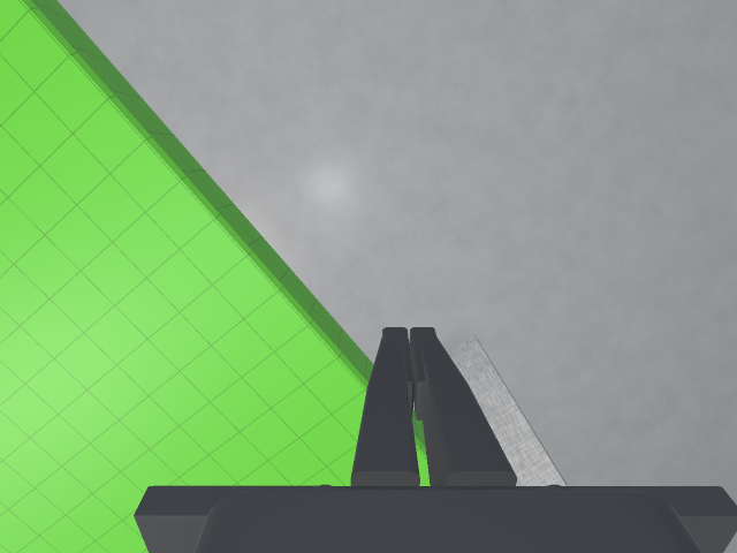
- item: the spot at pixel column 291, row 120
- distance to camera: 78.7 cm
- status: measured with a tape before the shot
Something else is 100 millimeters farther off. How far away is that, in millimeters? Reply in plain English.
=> That comes to 887 millimeters.
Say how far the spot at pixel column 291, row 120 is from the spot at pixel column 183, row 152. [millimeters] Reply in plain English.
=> Straight-line distance, the spot at pixel column 291, row 120 to the spot at pixel column 183, row 152: 663 millimeters.
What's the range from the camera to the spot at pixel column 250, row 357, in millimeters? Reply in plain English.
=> The spot at pixel column 250, row 357 is at a depth of 171 millimeters.
